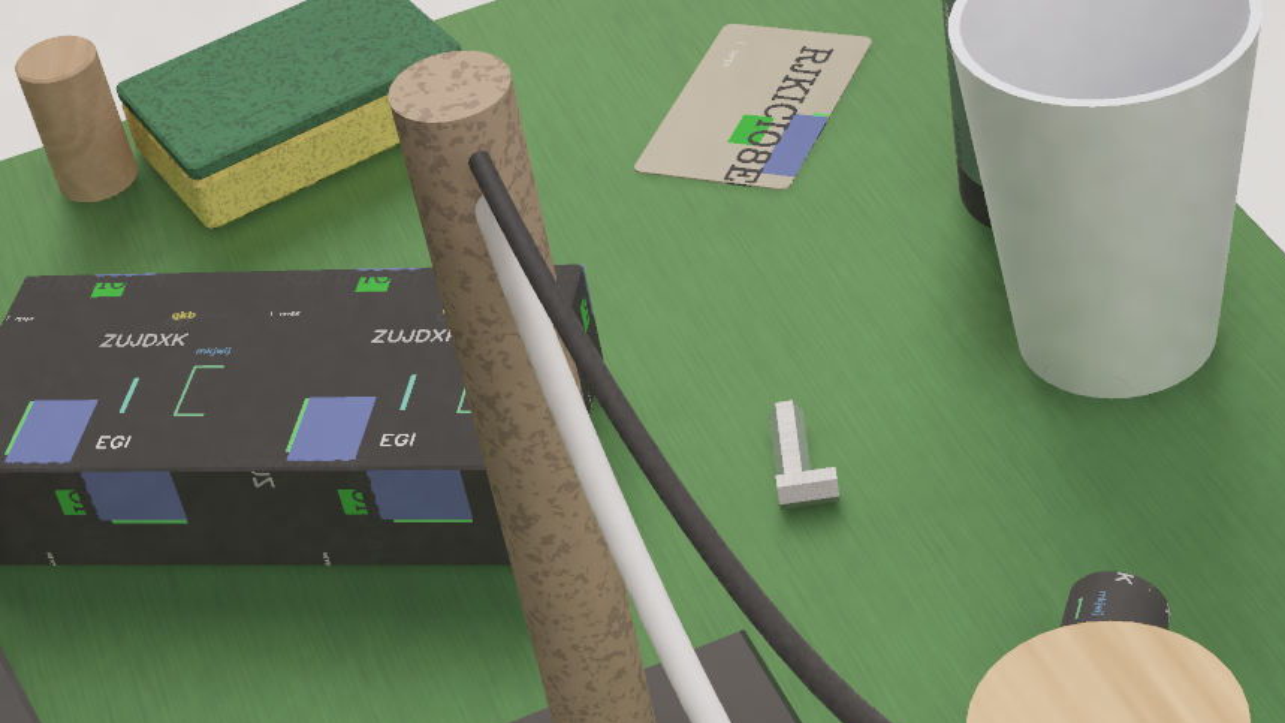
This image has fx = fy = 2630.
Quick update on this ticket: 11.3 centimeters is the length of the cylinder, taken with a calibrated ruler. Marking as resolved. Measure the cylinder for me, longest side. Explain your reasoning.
Physical size = 11.3 cm (your figure)
There's nothing to calculate: the length is 11.3 cm.
